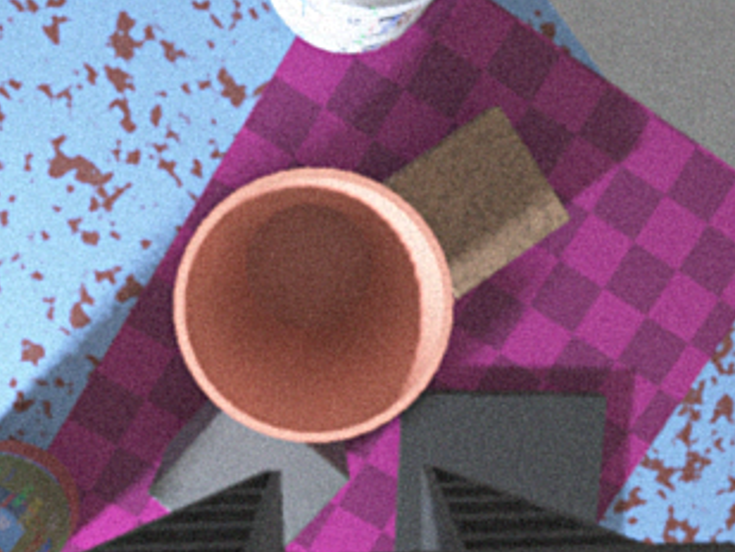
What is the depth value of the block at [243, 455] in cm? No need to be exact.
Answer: 31
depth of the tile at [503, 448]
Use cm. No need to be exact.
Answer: 37
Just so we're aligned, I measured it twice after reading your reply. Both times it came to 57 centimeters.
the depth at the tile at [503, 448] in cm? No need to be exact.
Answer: 57
